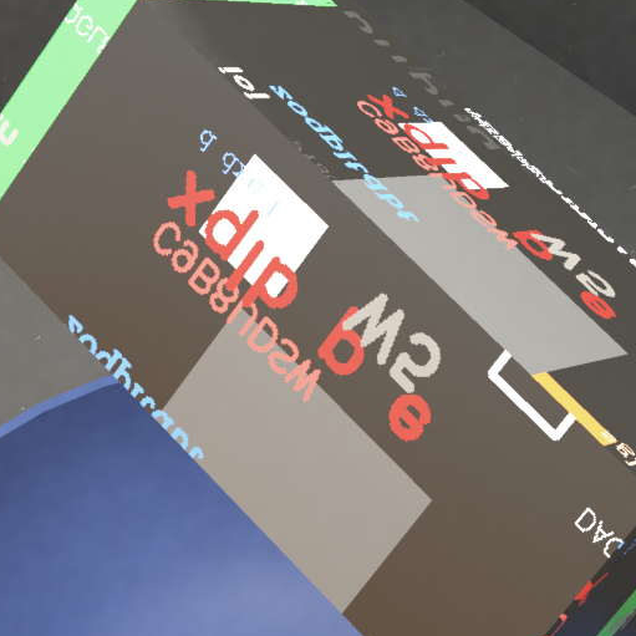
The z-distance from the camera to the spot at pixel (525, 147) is 790mm.
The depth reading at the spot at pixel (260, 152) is 539mm.
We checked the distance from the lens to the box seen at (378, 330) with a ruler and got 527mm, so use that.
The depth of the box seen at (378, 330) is 527mm.
